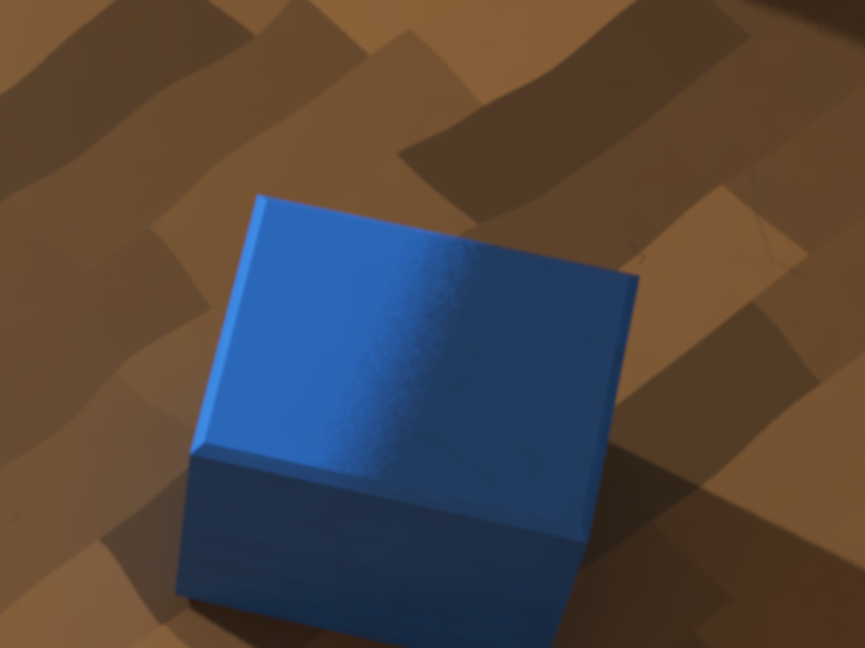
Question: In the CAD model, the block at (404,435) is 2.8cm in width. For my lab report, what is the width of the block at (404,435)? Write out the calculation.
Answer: Real size: about 2.8 cm (given)
No estimate is needed, so the answer is 2.8 cm.
